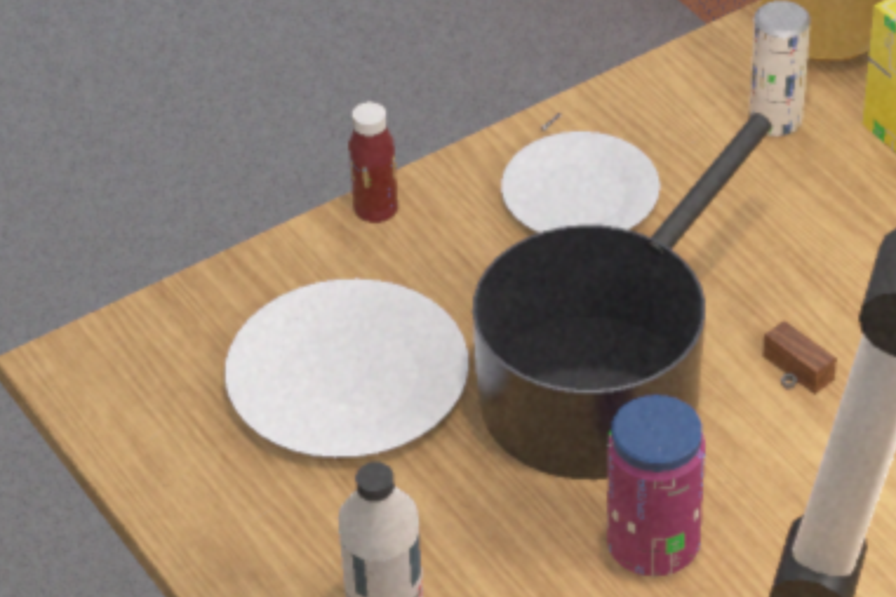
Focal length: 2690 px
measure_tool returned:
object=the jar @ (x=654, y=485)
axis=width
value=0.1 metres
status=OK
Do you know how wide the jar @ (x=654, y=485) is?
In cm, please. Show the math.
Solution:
Actual span = 10.0 cm, as given
No estimate is needed, so the answer is 10.0 cm.
